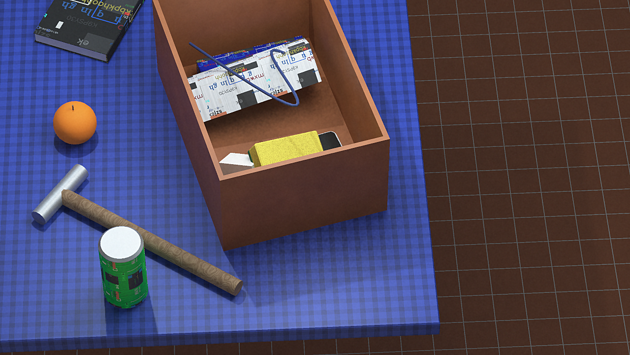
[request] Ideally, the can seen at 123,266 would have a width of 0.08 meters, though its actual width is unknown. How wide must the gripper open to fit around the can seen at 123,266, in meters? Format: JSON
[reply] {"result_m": 0.06}
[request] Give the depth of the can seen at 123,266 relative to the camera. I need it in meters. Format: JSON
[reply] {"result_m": 3.23}
